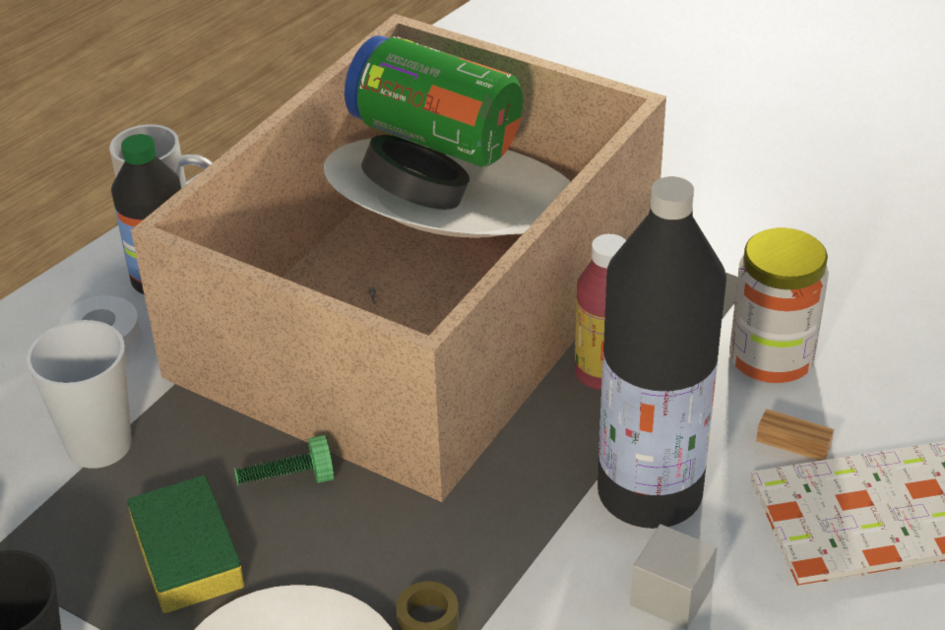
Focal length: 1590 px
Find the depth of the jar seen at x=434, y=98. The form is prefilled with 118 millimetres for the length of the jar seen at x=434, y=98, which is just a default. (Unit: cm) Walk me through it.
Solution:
Actual size ≈ 16.6 cm
Edges: (347, 71), (517, 127)
Size in the image = √((517 - 347)² + (127 - 71)²) = 179 px
Depth = focal length × actual size / size in the image = 1590 × 16.6 / 179 = 147.5 cm
